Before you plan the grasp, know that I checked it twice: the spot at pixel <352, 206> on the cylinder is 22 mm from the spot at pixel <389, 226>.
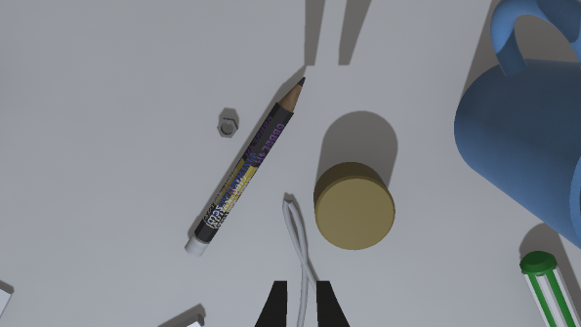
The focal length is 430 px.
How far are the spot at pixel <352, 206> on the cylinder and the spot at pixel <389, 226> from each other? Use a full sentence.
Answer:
The straight-line distance between the spot at pixel <352, 206> on the cylinder and the spot at pixel <389, 226> is 22 mm.
